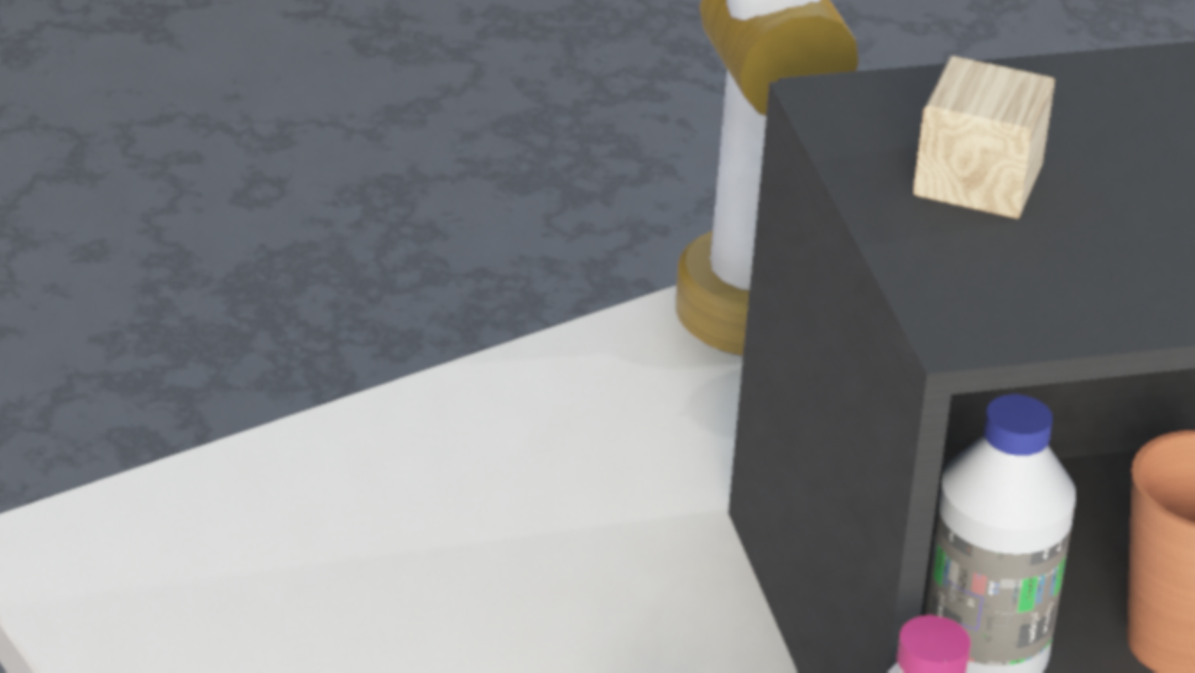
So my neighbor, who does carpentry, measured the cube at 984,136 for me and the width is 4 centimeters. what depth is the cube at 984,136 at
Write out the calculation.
Real size = 4.0 cm (your figure)
Edge pixels: (923, 123), (1042, 150)
Size in pixels = sqrt((1042 - 923)^2 + (150 - 123)^2) = 122 px
Focal length ≈ 3420 px
Depth = focal length * real size / size in pixels = 3420 * 4.0 / 122 = 112.1 cm
